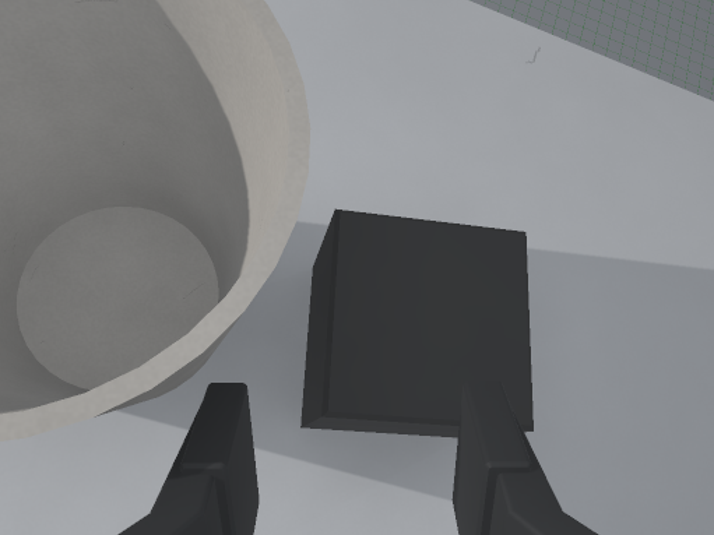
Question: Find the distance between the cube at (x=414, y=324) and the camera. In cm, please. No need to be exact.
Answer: approx. 13 centimeters

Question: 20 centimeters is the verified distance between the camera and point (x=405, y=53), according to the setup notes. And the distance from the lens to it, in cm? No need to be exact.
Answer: 20 centimeters

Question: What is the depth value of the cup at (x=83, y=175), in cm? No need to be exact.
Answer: approx. 15 centimeters

